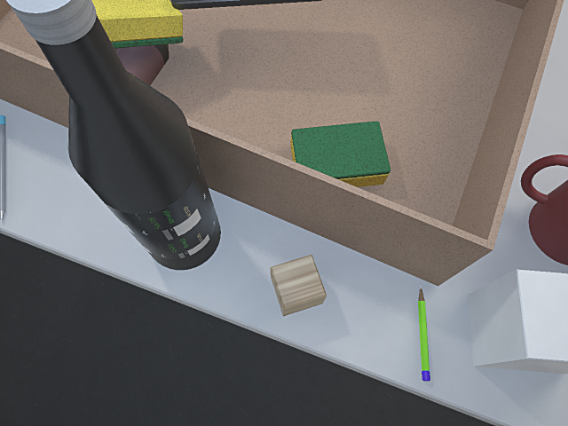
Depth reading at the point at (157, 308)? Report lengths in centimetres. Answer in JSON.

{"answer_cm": 114.8}

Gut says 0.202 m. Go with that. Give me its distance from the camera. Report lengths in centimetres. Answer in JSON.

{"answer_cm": 114.8}

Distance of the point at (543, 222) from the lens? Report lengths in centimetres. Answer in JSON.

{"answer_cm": 44.3}

